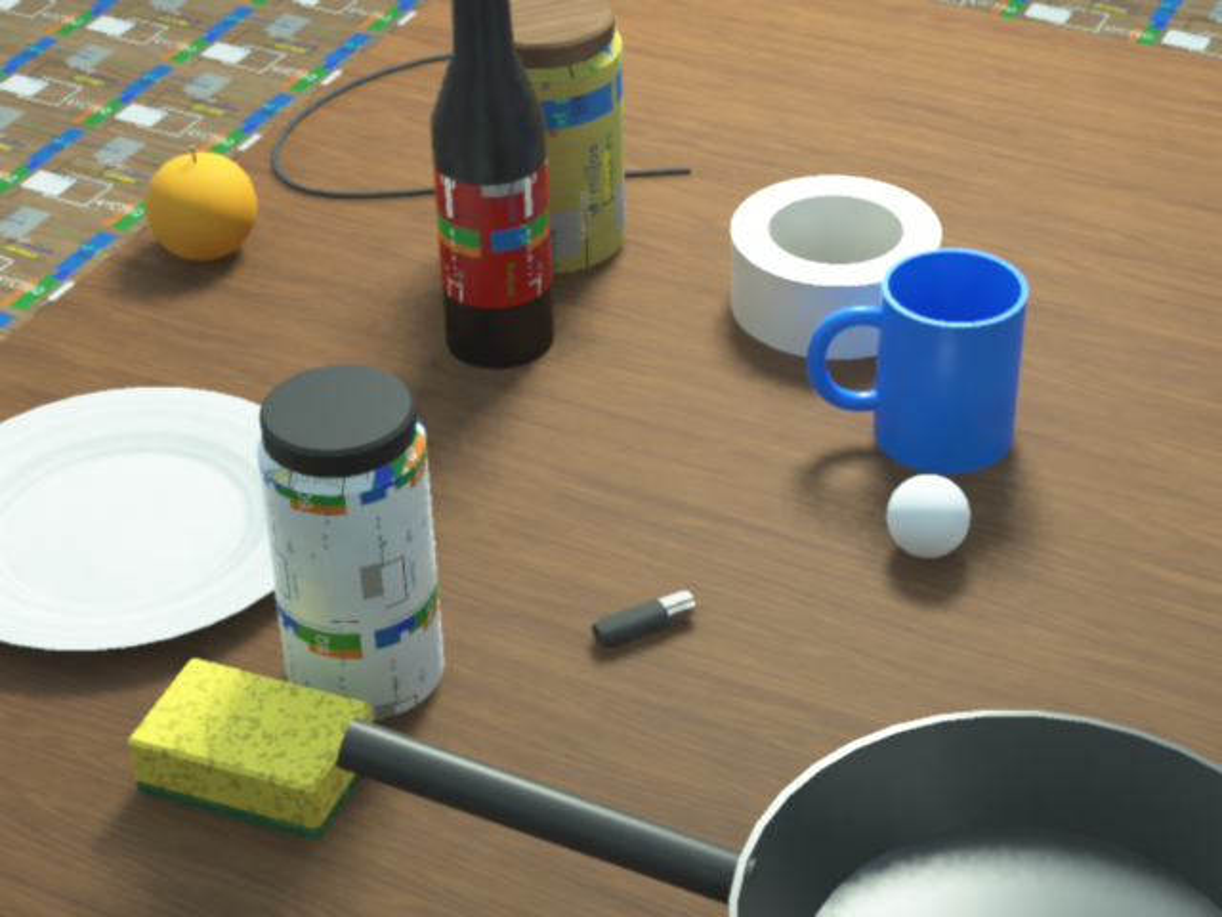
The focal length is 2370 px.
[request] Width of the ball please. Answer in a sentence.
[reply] The width across the ball works out to 38 millimeters.
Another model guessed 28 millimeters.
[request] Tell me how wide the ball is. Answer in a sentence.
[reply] Edge to edge, the ball spans 38 millimeters.
